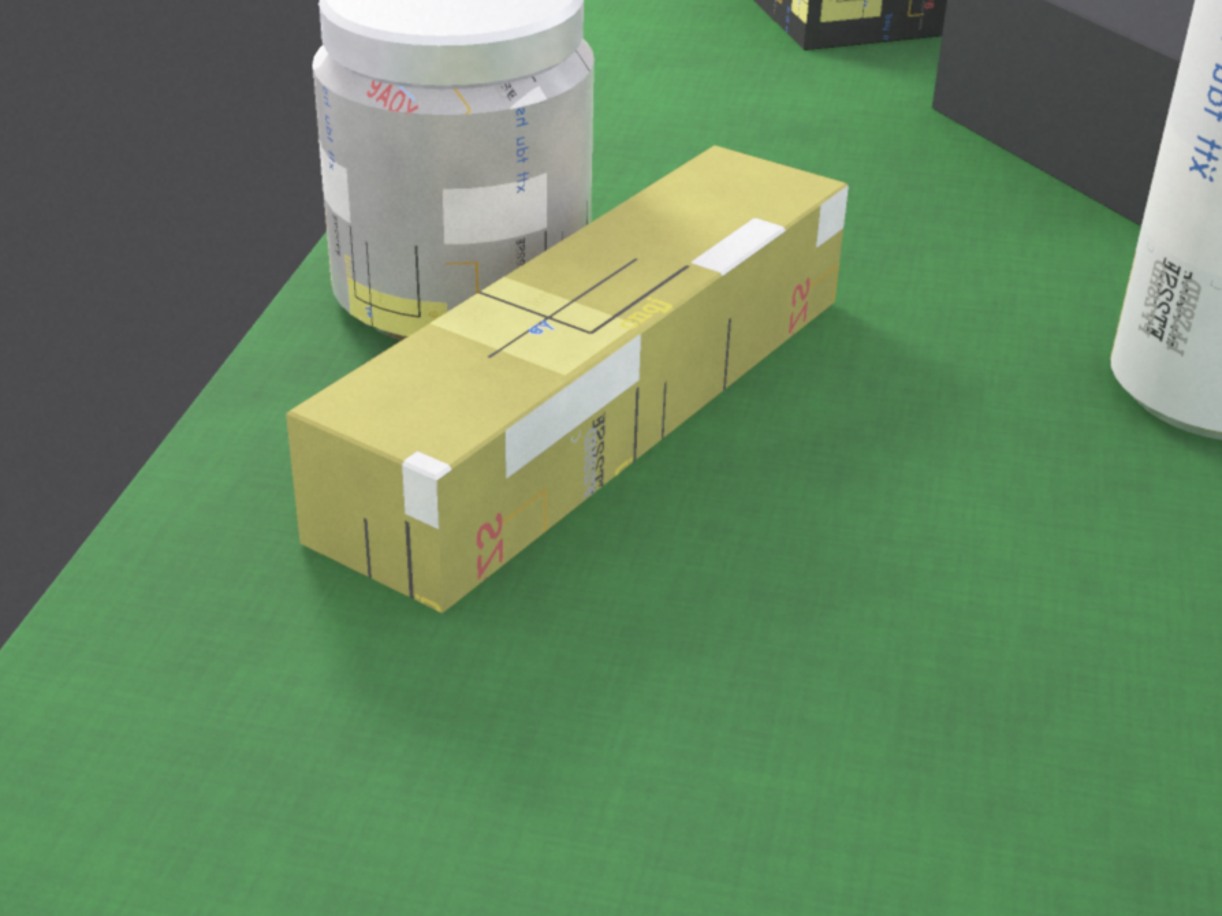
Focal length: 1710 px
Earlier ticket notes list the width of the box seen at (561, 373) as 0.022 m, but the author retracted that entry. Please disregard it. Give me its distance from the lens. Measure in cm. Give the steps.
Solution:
Real span ~ 6.1 cm
Opposite edges: (515, 269), (634, 460)
Apparent span = sqrt((634 - 515)**2 + (460 - 269)**2) = 225 px
Depth = focal length * real span / apparent span = 1710 * 6.1 / 225 = 46.4 cm
